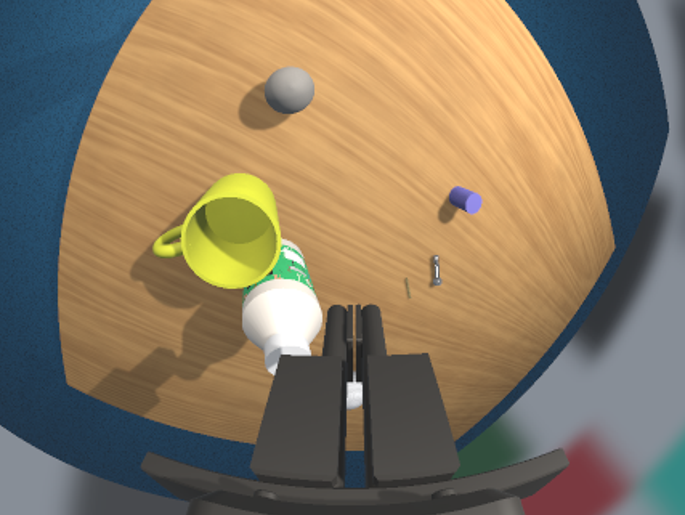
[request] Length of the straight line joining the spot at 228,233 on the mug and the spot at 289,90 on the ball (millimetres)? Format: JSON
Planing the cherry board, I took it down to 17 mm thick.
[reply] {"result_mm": 138}
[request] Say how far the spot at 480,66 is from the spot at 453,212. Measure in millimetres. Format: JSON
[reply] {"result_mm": 178}
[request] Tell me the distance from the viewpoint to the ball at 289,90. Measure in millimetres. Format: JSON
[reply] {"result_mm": 172}
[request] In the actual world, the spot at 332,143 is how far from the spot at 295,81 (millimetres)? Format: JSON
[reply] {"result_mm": 74}
